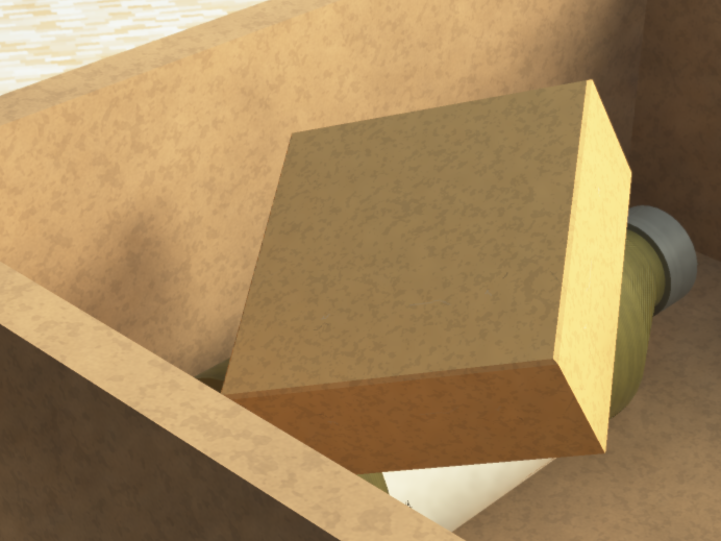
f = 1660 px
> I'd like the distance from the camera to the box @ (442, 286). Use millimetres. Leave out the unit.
322
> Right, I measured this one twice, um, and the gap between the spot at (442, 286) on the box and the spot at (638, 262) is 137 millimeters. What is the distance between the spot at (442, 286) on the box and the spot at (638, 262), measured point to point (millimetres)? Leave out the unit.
137
